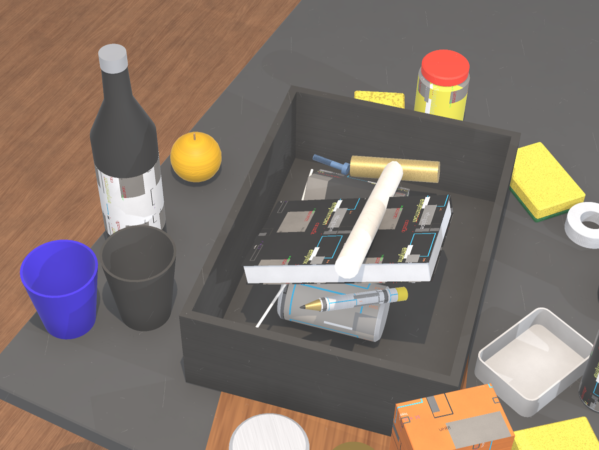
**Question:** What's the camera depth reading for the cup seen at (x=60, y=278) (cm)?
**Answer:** I'd say 130.1 centimeters.

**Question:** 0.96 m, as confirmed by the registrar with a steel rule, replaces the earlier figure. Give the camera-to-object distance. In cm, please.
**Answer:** The answer is 96 centimeters.

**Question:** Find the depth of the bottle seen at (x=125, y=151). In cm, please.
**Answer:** The depth is 90.9 centimeters.

